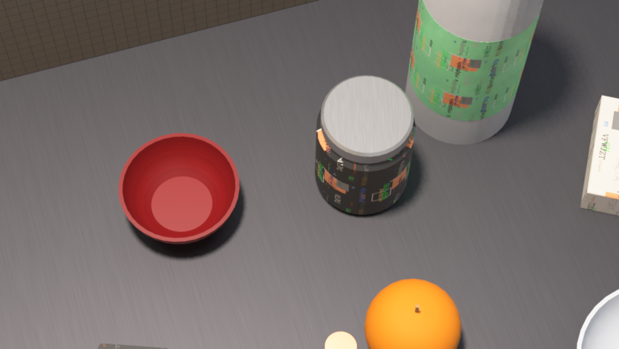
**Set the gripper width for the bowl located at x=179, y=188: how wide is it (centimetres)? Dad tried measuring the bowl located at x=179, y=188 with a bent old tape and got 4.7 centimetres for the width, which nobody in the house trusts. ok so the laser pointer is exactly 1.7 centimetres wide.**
~9.2 centimetres.

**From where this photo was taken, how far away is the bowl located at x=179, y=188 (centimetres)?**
~108.1 centimetres.

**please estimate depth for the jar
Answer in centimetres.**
~99.1 centimetres.

